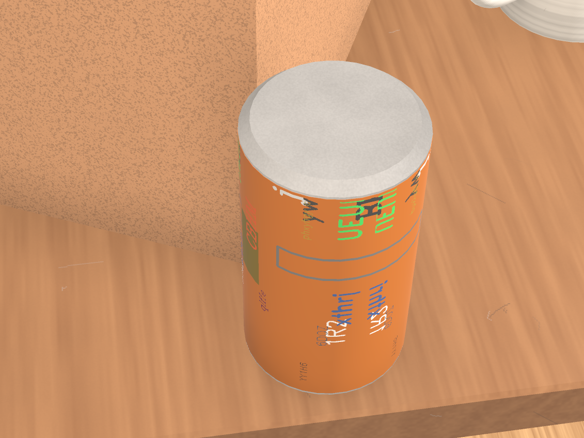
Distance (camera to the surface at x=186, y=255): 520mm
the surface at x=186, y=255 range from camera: 520mm
